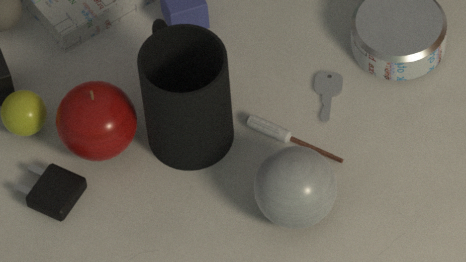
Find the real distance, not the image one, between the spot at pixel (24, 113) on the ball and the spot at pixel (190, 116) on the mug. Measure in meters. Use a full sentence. The distance from the spot at pixel (24, 113) on the ball to the spot at pixel (190, 116) on the mug is 0.16 m.
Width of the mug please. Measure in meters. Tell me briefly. The mug has a width of 0.07 m.
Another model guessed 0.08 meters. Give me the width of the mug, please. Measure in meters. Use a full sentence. The physical width of the mug comes out to 0.07 m.
